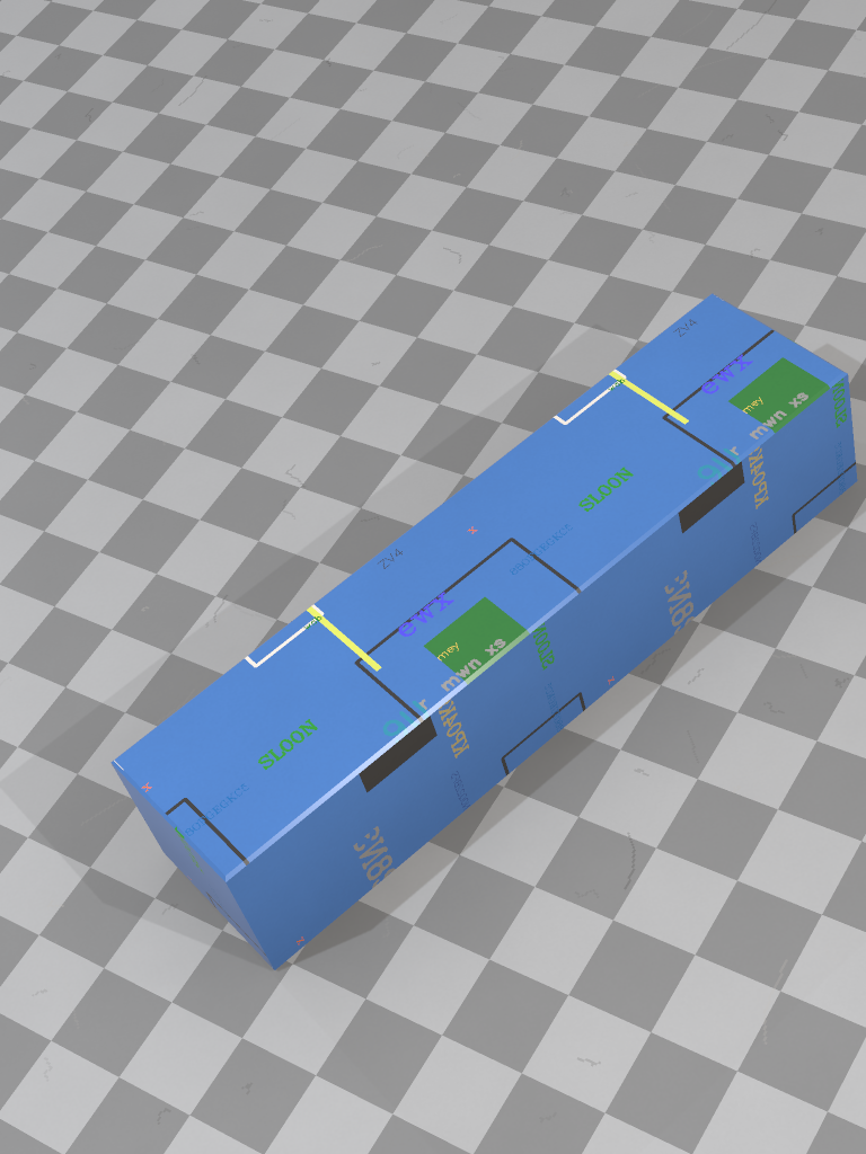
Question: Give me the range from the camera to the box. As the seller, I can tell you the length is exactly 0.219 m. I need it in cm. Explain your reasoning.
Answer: True size ≈ 21.9 cm (your figure)
Opposite edges: (184, 873), (807, 350)
Size in pixels = √((807 - 184)² + (873 - 350)²) = 813 px
Focal length ≈ 2070 px
Distance = focal length · true size / size in pixels = 2070 · 21.9 / 813 = 55.8 cm
